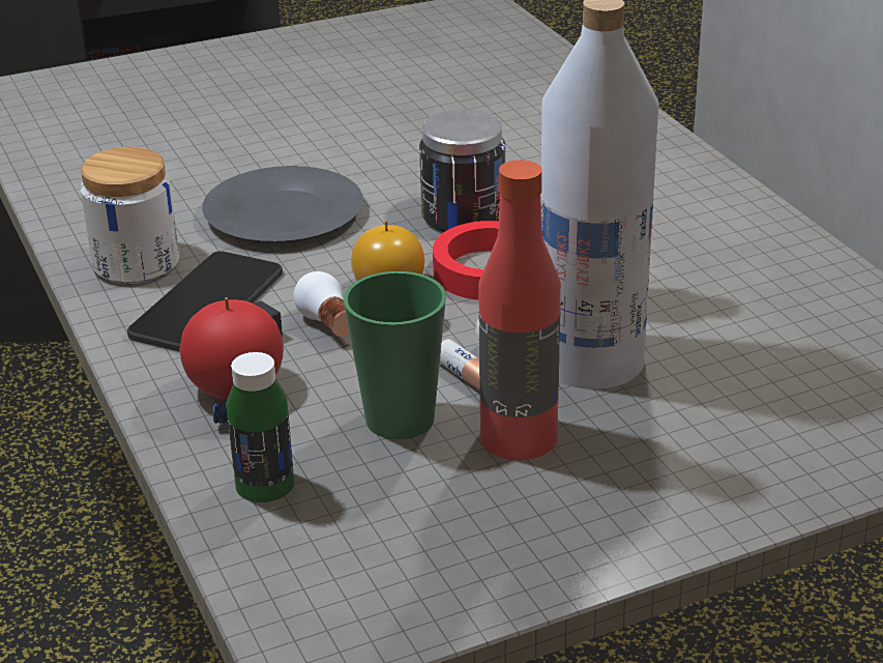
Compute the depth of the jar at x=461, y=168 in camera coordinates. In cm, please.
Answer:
147.3 cm
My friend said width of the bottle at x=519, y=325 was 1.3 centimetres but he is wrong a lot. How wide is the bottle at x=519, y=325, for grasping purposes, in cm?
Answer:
5.8 cm
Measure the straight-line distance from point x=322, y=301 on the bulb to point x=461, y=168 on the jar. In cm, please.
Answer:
20.6 cm
